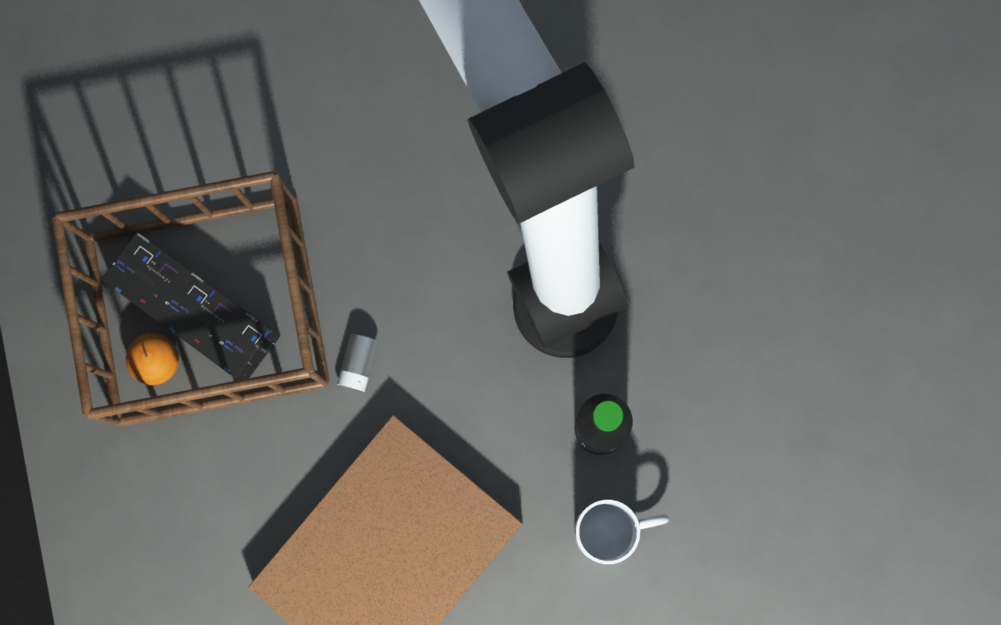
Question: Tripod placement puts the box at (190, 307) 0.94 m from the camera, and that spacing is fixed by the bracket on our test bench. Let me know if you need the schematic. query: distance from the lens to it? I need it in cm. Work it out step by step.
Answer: Distance ≈ 94.0 cm, as given
No estimate is needed, so the answer is 94.0 cm.
